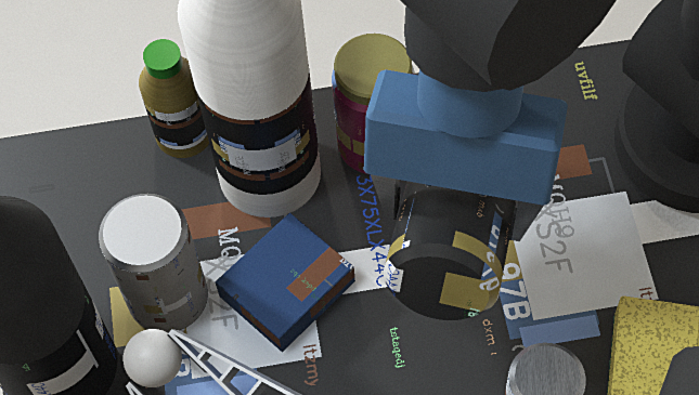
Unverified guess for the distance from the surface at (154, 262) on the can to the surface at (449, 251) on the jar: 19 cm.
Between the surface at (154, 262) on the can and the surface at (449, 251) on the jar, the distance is 25.3 cm.
